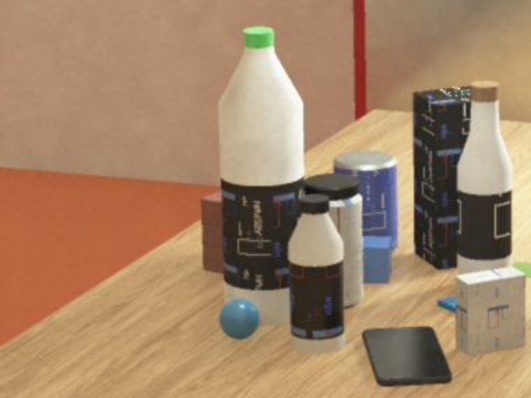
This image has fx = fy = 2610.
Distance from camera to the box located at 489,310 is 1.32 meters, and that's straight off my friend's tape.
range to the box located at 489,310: 1.32 meters
